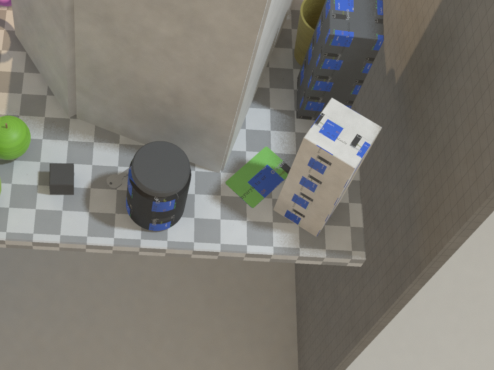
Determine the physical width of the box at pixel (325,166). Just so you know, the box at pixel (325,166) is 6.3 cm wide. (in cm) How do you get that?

True size ≈ 6.3 cm (as stated)
There's nothing to calculate: the width is 6.3 cm.
